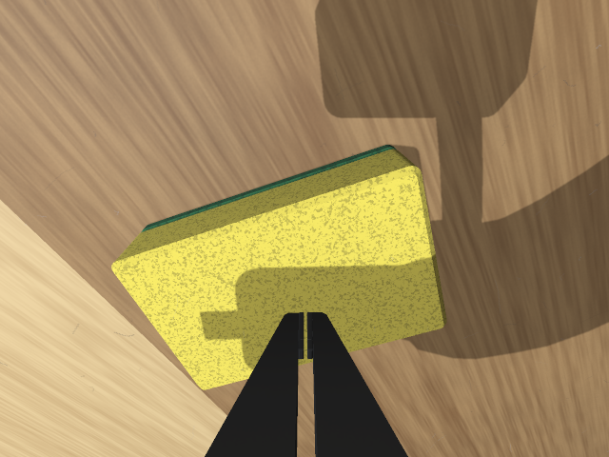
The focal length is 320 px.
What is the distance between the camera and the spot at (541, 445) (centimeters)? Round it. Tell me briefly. Roughly 22 cm.
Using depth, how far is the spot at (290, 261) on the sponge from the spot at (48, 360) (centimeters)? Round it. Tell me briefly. My estimate is 16 cm.
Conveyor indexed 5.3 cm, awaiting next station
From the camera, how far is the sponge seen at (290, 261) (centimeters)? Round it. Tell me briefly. It's about 11 cm away.
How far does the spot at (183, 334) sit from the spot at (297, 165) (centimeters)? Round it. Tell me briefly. Just about 8 cm.
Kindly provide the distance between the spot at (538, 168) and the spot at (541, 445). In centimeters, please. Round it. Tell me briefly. My estimate is 20 cm.
